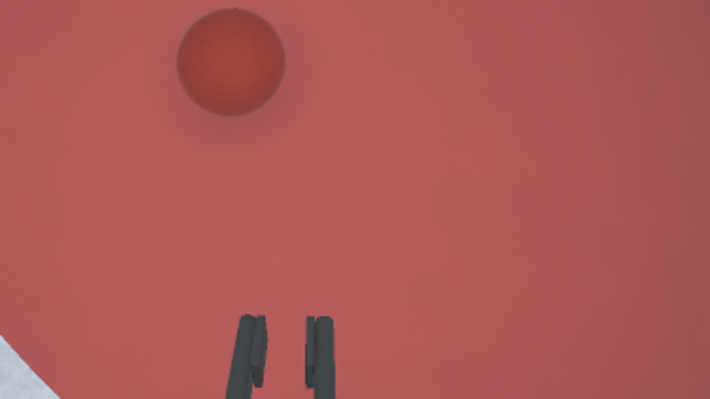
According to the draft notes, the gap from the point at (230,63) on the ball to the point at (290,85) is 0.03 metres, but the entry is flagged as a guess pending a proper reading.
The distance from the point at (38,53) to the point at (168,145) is 0.13 metres.
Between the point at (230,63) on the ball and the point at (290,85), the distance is 0.08 metres.
